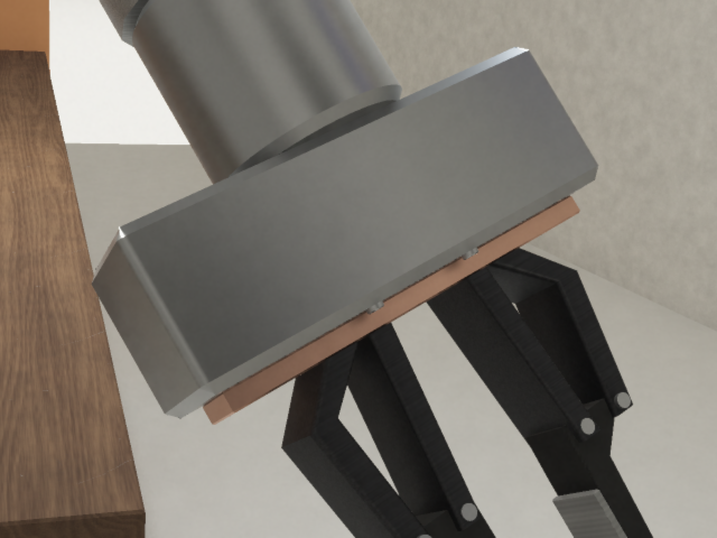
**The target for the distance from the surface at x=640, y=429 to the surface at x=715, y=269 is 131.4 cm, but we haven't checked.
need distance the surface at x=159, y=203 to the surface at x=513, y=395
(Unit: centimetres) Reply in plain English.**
443 cm

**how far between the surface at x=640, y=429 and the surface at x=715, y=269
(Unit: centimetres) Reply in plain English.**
The distance is about 99 cm.

